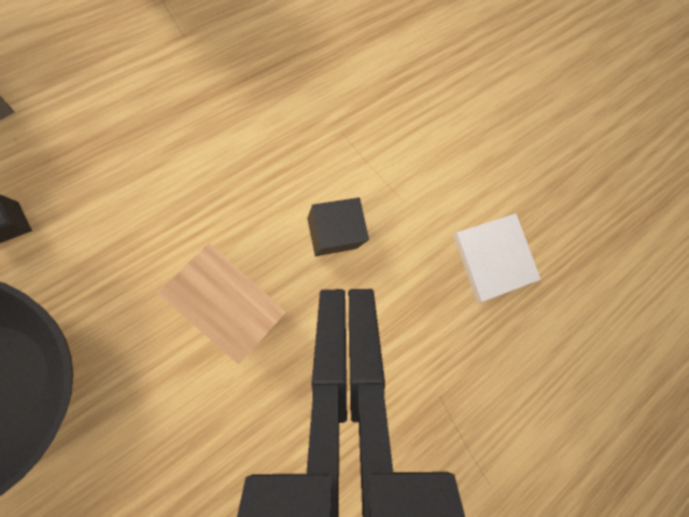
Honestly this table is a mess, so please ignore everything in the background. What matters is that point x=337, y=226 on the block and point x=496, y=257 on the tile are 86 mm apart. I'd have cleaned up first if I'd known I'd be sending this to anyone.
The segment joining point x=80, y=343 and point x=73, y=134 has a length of 87 mm.
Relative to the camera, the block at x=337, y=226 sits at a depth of 139 mm.
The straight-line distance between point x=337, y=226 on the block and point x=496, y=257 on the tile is 86 mm.
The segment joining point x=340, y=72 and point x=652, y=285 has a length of 207 mm.
